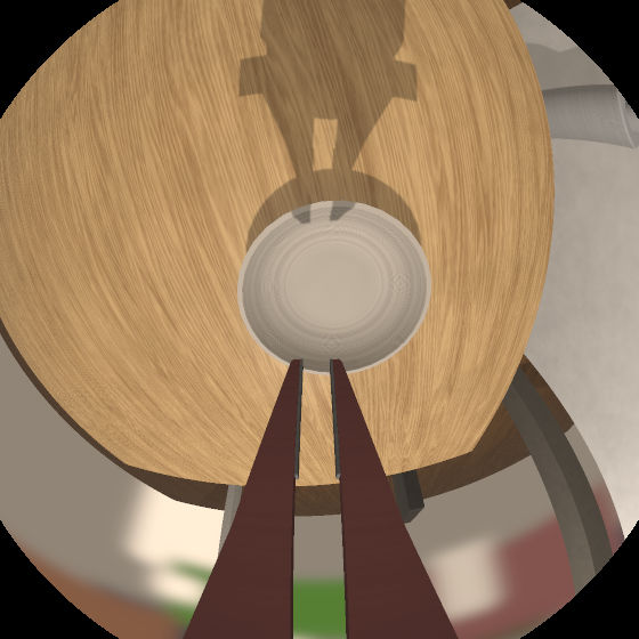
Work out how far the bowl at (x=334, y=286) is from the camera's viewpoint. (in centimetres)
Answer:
about 15.4 cm
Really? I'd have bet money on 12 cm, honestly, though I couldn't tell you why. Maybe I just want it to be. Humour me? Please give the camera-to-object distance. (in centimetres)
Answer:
about 15.4 cm
